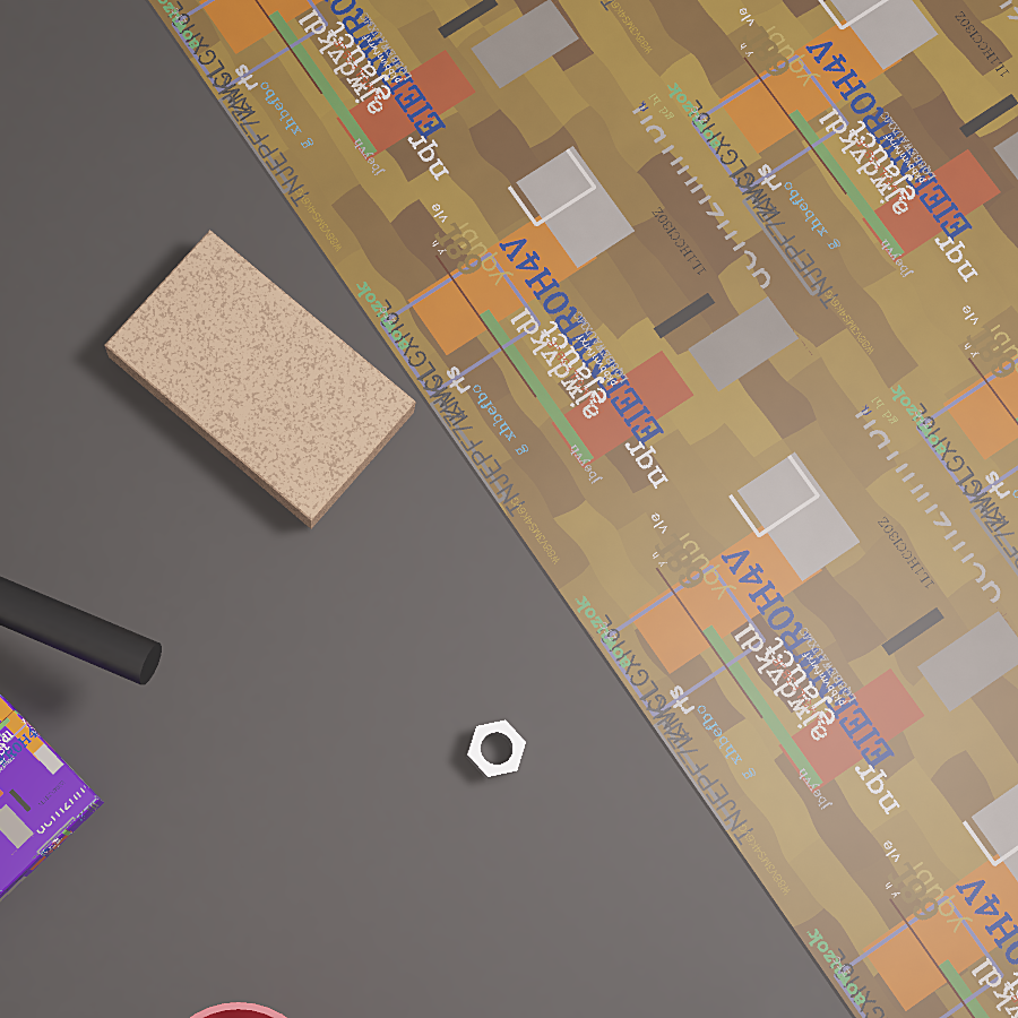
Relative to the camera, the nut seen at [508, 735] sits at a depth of 108.1cm.
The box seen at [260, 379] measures 8.3cm across.
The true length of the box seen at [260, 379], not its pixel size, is 14.1cm.
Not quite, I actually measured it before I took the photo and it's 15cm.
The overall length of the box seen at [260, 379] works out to 15cm.
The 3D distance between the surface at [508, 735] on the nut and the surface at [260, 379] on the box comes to 23.3cm.
